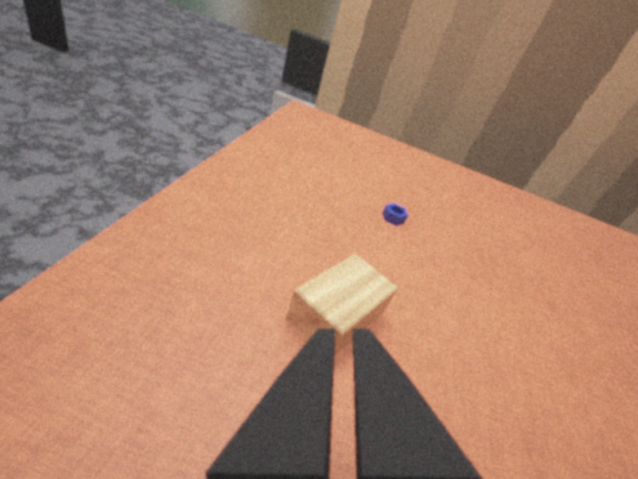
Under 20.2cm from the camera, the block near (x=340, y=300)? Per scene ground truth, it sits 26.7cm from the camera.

no

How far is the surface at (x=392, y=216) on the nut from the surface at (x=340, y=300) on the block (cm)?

19.5

